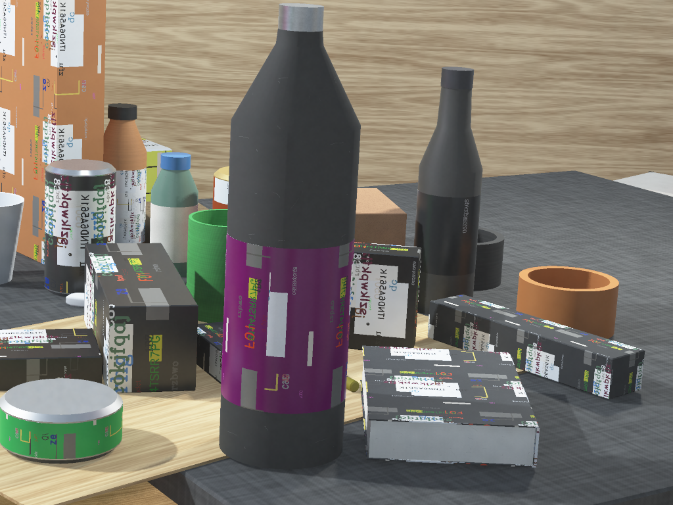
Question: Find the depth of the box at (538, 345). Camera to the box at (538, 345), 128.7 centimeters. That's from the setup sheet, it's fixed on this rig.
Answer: 128.7 centimeters.

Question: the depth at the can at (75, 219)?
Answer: 143.7 centimeters.

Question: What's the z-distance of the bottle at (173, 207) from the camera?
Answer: 153.3 centimeters.

